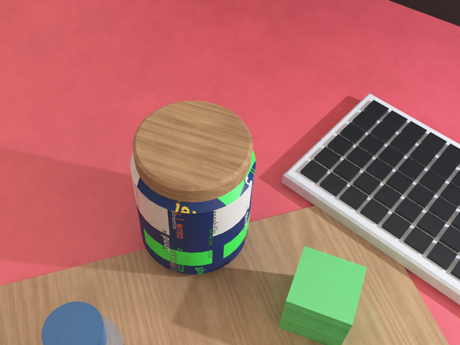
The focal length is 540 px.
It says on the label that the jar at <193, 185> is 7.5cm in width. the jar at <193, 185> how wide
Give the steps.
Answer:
Real span ~ 7.5 cm (as stated)
So the width is 7.5 cm.
